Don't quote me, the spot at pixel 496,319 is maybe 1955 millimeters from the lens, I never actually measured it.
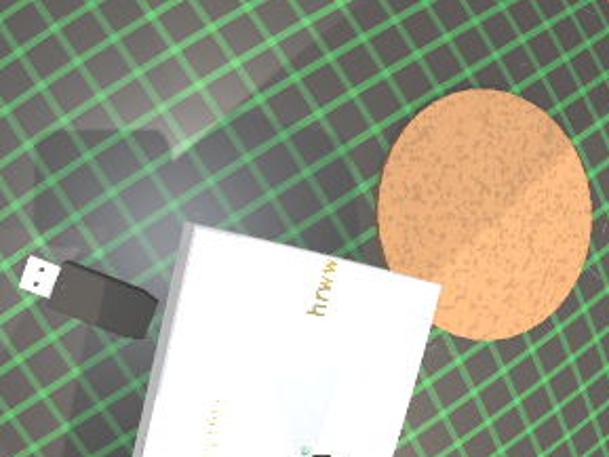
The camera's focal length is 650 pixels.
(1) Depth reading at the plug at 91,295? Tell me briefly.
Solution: Roughly 210 millimeters.
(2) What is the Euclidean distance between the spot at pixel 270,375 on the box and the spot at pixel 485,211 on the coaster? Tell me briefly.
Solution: Approximately 124 millimeters.
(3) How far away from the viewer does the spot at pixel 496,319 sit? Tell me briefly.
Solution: Roughly 250 millimeters.
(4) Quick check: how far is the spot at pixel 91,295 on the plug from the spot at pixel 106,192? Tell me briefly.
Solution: Approximately 37 millimeters.
